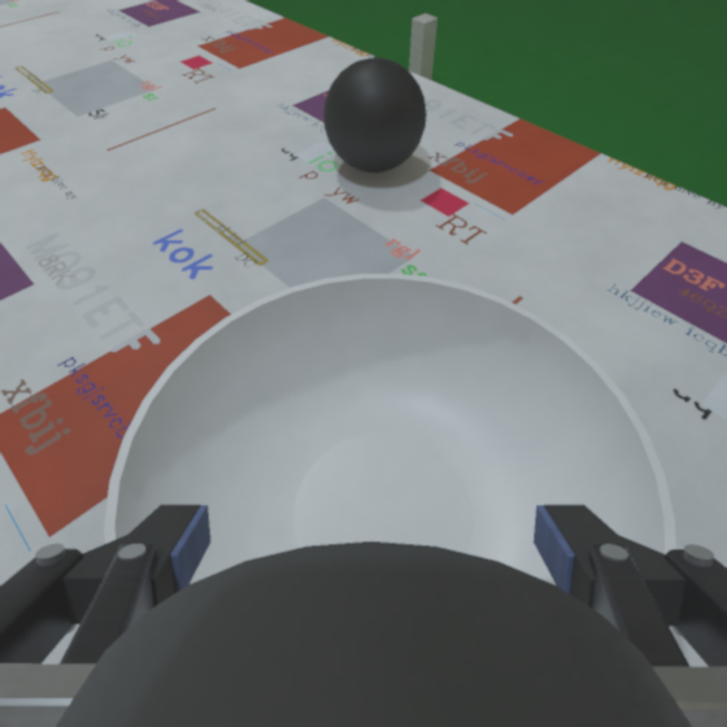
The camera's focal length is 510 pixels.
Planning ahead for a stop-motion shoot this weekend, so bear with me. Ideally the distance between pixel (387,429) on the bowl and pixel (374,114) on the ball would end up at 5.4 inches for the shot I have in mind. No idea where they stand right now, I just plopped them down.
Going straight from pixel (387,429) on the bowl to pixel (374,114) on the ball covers 7.6 inches.
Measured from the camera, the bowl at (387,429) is 8.7 inches away.
